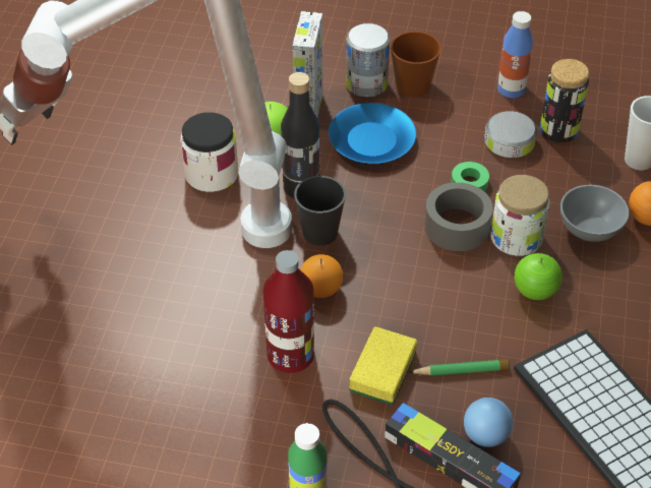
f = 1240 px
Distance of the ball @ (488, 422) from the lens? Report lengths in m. 1.65 m
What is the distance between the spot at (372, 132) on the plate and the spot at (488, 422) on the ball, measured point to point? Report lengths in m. 0.64 m
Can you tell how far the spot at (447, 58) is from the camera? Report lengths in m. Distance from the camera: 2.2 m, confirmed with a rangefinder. 2.2 m
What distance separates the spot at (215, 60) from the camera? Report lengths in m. 2.2 m
